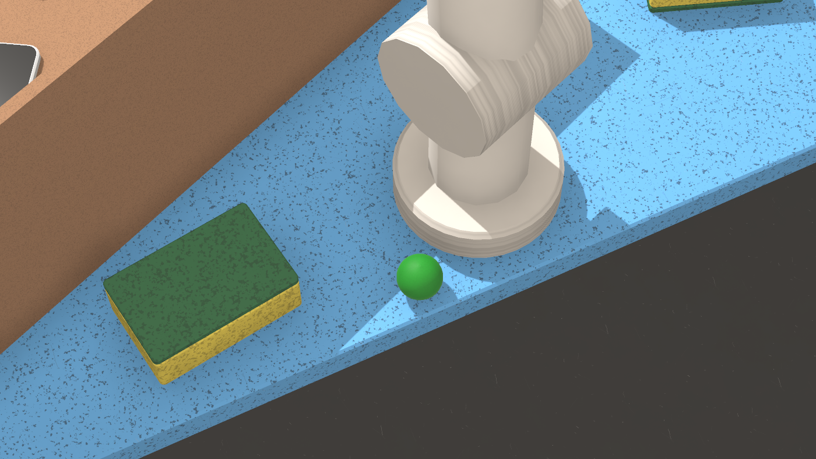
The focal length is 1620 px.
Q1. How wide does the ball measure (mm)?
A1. 32 millimetres

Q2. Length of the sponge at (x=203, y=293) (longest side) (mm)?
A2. 118 millimetres

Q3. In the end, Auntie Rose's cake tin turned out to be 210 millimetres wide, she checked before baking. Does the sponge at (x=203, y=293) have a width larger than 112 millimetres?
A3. no

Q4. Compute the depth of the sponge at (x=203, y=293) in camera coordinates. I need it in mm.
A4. 1107 millimetres

